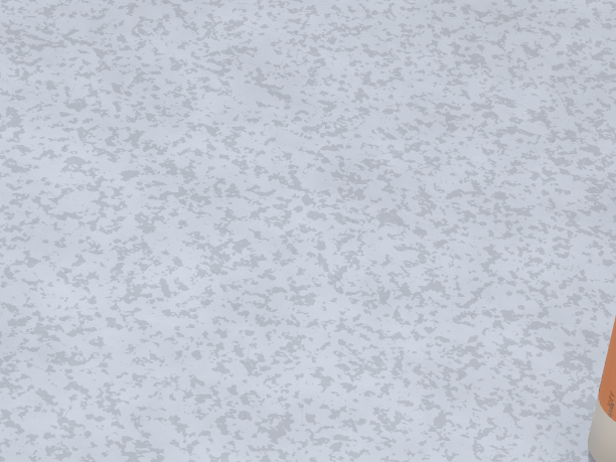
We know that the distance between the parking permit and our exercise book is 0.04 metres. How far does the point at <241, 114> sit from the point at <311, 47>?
0.1 metres.
